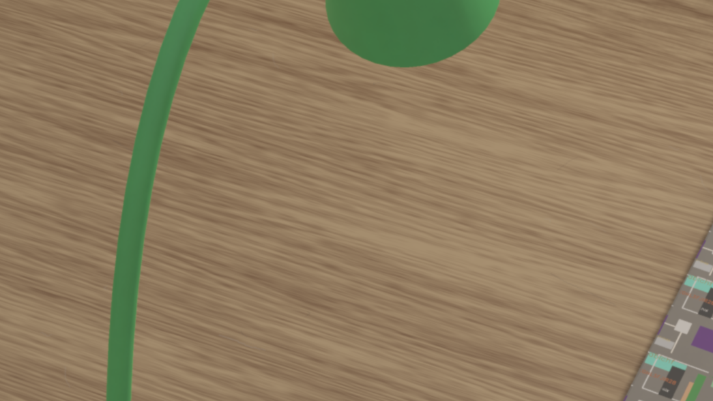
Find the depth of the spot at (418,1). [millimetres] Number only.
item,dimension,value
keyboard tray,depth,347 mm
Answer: 791
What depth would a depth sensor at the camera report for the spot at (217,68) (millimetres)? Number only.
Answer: 1230
